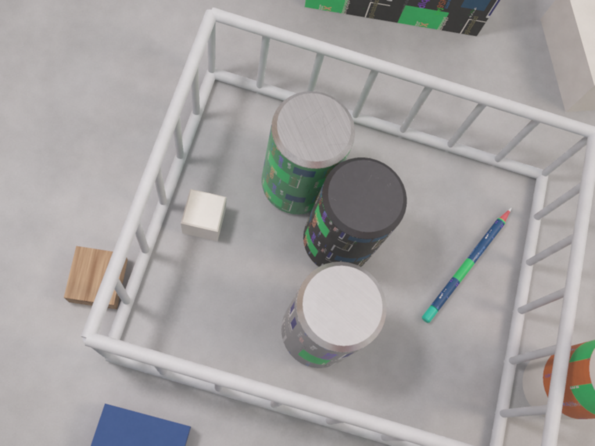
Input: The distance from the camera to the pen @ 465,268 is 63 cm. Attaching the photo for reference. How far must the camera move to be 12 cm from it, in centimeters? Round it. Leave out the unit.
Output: 51
